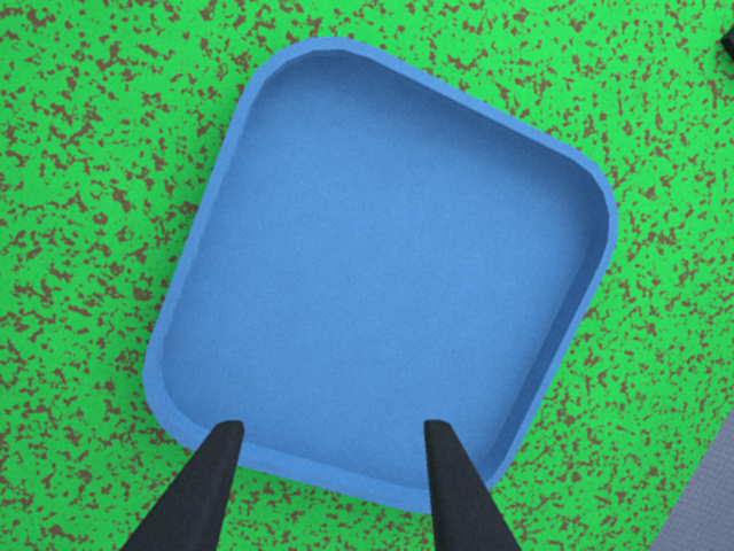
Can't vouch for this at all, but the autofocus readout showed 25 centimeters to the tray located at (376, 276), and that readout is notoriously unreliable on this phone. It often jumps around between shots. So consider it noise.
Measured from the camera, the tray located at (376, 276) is 35 centimeters away.
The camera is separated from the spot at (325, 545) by 40 centimeters.
